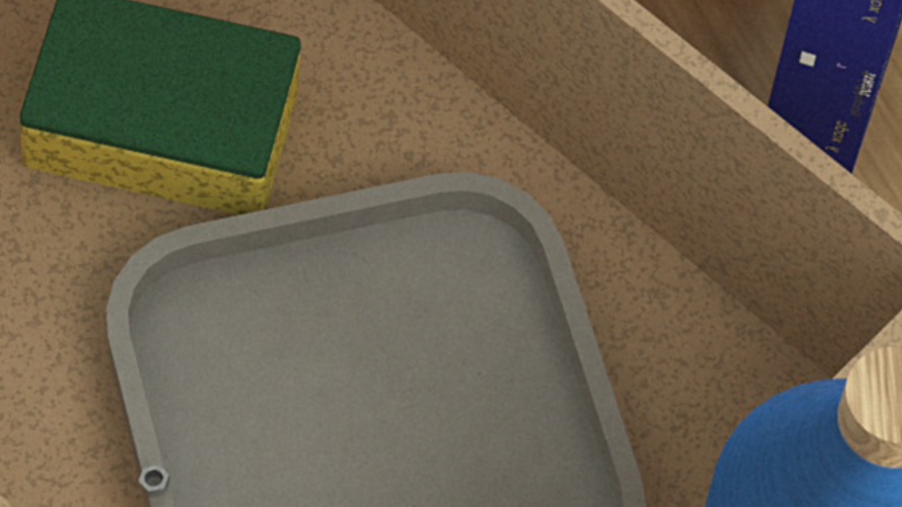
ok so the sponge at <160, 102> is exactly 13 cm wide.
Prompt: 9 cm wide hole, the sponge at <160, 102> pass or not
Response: no

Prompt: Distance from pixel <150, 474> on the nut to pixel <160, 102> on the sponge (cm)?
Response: 19

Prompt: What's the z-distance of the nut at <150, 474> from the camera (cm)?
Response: 186

